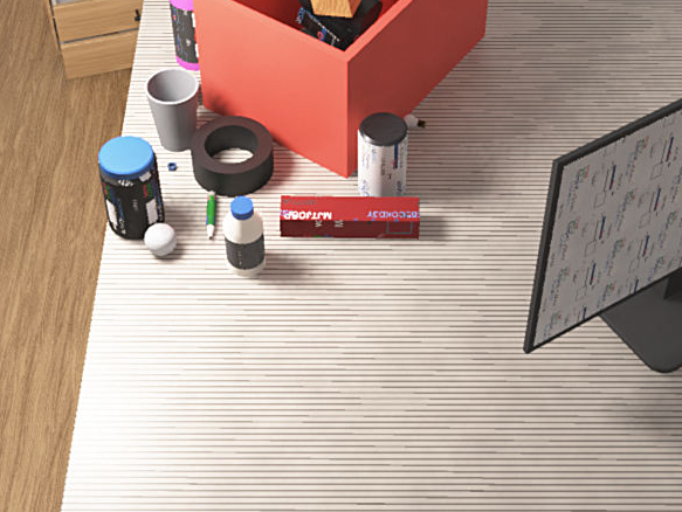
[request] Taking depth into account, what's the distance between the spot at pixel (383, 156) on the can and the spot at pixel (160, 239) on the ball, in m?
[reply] 0.32m
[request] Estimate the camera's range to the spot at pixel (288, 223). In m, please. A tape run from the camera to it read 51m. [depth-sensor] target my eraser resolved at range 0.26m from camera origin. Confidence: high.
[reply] 51m can't be right. It looks like about 1.85m.
